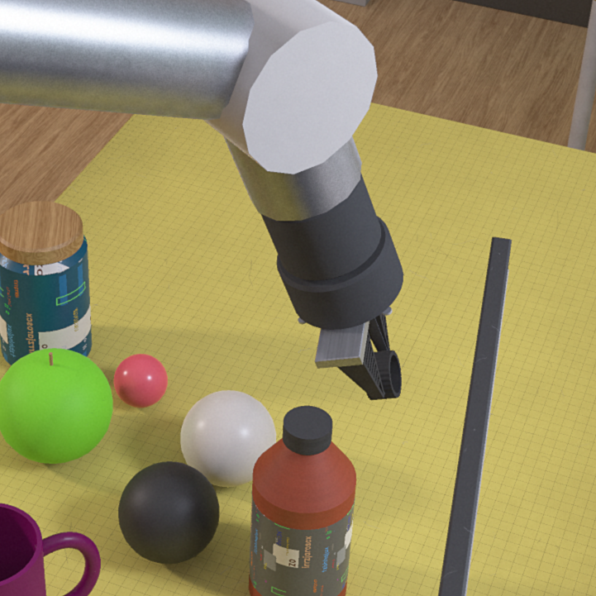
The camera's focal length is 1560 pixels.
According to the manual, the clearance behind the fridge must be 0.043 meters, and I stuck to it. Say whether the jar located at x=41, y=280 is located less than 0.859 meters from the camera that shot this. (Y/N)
N
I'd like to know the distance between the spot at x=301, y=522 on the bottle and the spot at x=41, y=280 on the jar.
My estimate is 0.294 meters.
